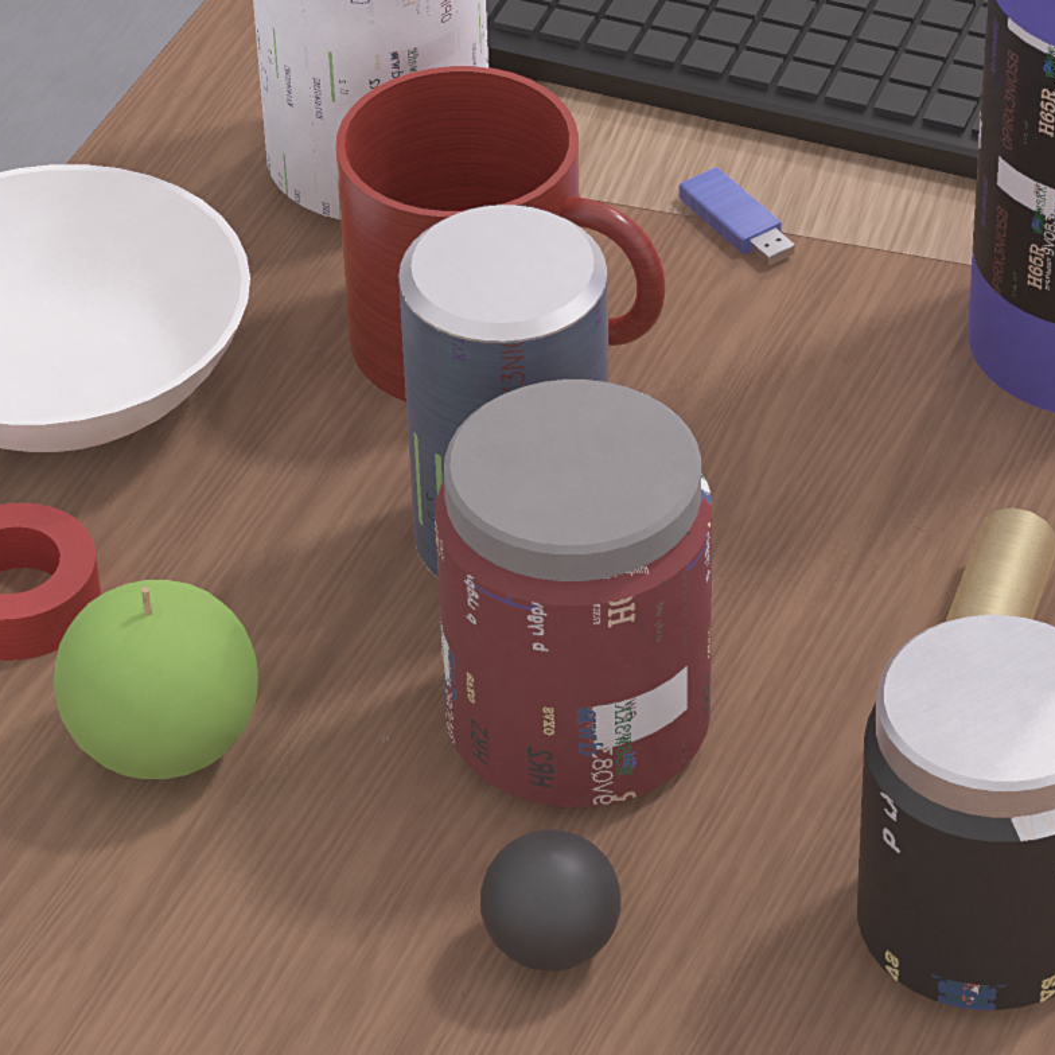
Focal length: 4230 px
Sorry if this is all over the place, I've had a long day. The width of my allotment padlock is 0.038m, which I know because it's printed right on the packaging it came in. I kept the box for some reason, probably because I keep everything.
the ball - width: 0.04m
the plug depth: 1.54m
